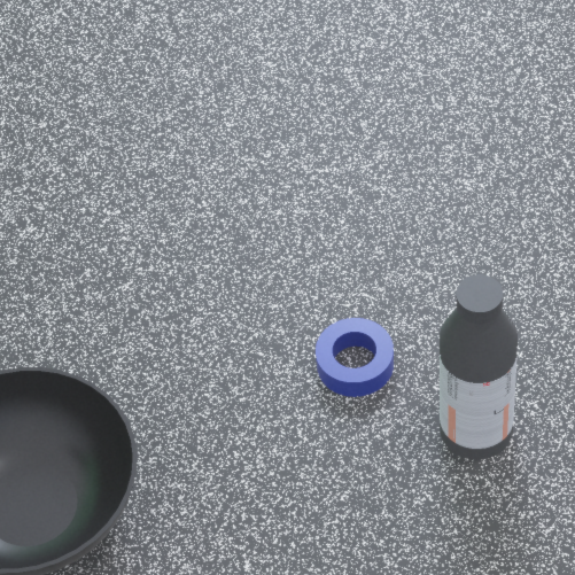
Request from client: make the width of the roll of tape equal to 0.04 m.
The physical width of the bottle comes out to 0.05 m.
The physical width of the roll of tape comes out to 0.06 m.
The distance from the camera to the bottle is 1.33 m.
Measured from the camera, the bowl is 1.43 m away.
